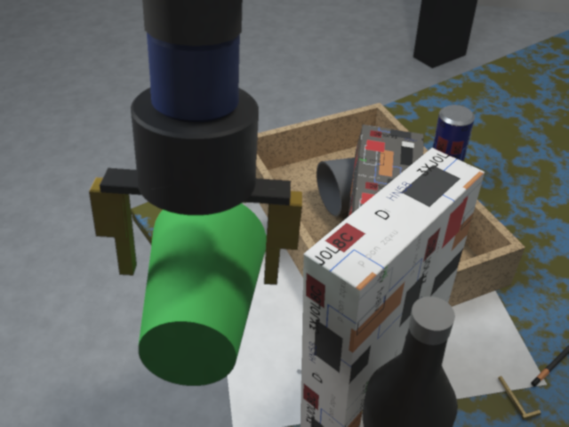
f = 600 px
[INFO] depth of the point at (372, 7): 347.3 cm
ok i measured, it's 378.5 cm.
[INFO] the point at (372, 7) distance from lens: 378.5 cm
